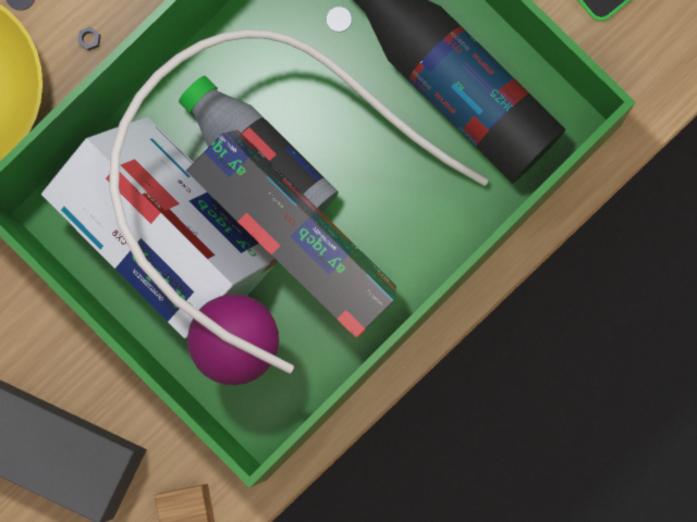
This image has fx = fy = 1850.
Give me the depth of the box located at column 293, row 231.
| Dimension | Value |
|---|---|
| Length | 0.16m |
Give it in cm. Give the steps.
Actual span ≈ 16.0 cm (given)
Edges: (208, 147), (379, 314)
Span in the image = √((379 − 208)² + (314 − 147)²) = 239 px
Distance = focal length × actual span ÷ span in the image = 1850 × 16.0 ÷ 239 = 123.8 cm
